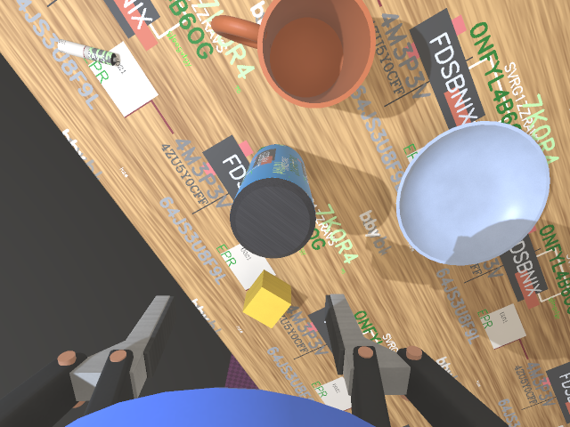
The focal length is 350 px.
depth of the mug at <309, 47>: 29.9 cm
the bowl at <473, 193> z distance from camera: 34.3 cm
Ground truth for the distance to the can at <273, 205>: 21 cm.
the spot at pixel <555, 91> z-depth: 31.4 cm
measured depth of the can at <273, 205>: 21 cm
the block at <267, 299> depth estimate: 34.8 cm
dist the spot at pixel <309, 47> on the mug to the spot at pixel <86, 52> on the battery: 18.5 cm
